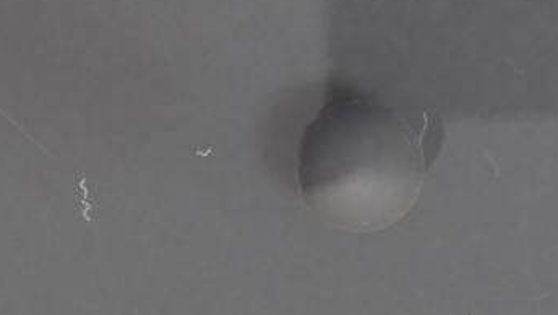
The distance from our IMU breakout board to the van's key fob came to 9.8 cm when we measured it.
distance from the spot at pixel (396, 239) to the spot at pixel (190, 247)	7.7 cm
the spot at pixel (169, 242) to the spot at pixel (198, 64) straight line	6.8 cm
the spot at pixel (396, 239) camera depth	28.3 cm
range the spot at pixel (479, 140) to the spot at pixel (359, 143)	6.4 cm
